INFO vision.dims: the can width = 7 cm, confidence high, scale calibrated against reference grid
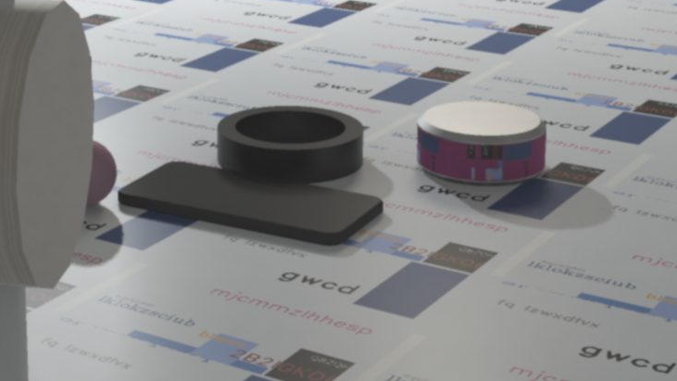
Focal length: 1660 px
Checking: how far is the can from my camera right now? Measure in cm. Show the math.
Physical span ≈ 7.0 cm (your figure)
Opposite edges: (417, 143), (545, 143)
Span in pixels = 545 − 417 = 128 px
Distance = focal length × physical span ÷ span in pixels = 1660 × 7.0 ÷ 128 = 90.8 cm
